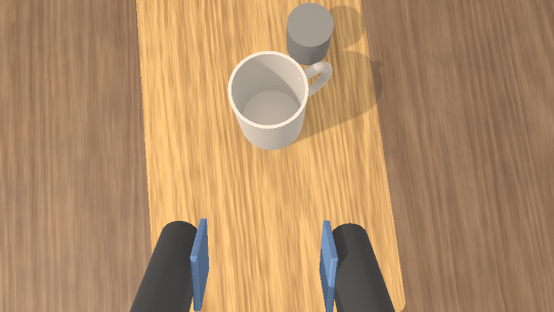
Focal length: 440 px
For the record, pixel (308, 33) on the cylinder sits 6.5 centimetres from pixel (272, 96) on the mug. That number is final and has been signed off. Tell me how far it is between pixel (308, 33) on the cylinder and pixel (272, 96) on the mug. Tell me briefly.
6.5 centimetres, going by the figure you gave.
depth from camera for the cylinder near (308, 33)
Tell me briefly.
That's 36.2 centimetres.
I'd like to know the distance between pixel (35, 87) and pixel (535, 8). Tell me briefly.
46.6 centimetres
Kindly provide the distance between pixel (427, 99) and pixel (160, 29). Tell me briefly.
25.4 centimetres
